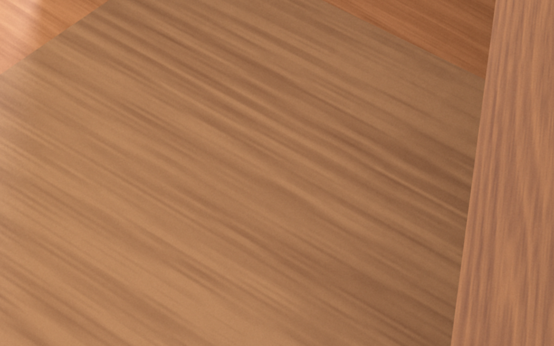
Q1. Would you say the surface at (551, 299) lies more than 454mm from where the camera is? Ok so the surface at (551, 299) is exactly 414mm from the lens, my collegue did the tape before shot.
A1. No

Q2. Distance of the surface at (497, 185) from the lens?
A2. 444mm

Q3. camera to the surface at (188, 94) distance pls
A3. 796mm

